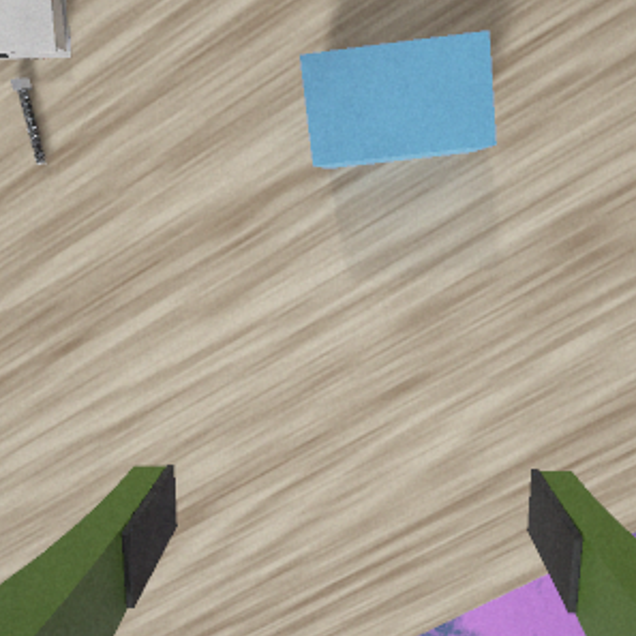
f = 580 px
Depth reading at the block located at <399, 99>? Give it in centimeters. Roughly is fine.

Approximately 16 centimetres.

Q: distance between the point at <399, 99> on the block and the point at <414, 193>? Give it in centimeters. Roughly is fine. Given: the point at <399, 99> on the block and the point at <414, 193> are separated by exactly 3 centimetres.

It comes to 3 centimetres.

